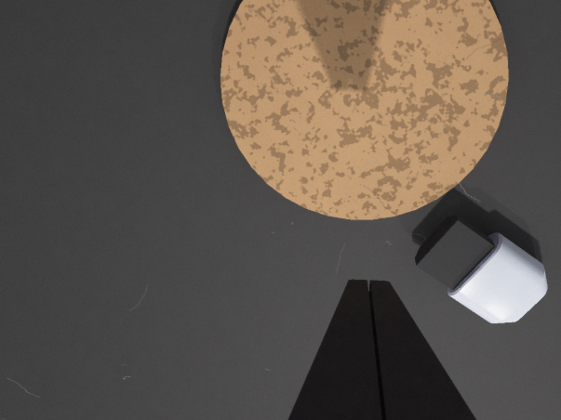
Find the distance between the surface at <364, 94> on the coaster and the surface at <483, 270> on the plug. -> 69 millimetres
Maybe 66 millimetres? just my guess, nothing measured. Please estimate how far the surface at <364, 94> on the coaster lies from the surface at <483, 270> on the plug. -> About 69 millimetres, straight-line.
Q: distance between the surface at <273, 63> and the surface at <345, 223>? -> 59 millimetres or so.
